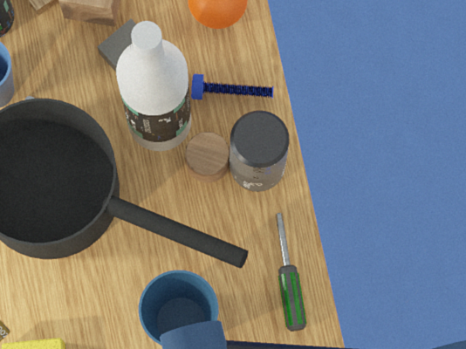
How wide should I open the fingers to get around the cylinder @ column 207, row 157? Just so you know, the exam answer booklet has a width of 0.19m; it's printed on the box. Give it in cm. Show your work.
Distance from the camera ≈ 171.3 cm
Edges: (186, 157), (229, 157)
Size in the image = 229 − 186 = 43 px
Focal length ≈ 1480 px
Actual size = distance from the camera × size in the image ÷ focal length = 171.3 × 43 ÷ 1480 = 5.0 cm
